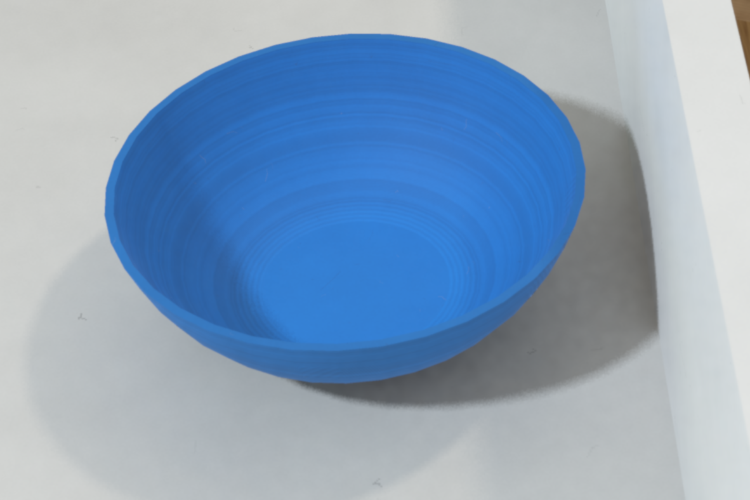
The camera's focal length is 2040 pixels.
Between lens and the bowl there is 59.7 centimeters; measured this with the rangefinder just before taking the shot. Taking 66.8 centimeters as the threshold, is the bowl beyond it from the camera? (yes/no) No.
